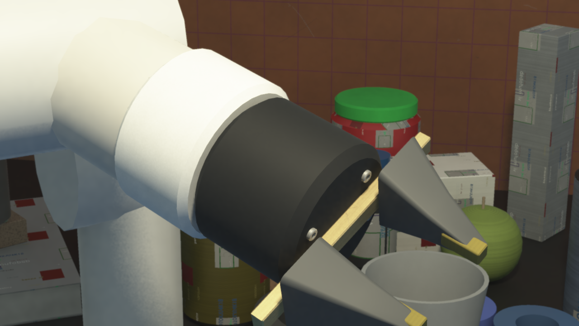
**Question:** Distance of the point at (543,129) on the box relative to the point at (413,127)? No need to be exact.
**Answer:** A straight line from the point at (543,129) on the box to the point at (413,127) would be 5 in long.

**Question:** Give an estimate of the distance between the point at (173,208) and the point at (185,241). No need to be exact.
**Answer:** The point at (173,208) and the point at (185,241) are 16 in apart.

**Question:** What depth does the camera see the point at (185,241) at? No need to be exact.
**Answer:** The range from the camera to the point at (185,241) is 33 in.

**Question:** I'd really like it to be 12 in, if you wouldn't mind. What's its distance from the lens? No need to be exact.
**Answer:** The point at (185,241) is at a depth of 33 in.

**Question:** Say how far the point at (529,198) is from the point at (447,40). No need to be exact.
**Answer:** From the point at (529,198) to the point at (447,40) it is 10 in.

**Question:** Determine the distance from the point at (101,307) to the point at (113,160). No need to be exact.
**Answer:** Straight-line distance, the point at (101,307) to the point at (113,160): 10 in.

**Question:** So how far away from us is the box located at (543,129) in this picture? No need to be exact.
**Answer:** The camera sees the box located at (543,129) at a depth of 39 in.

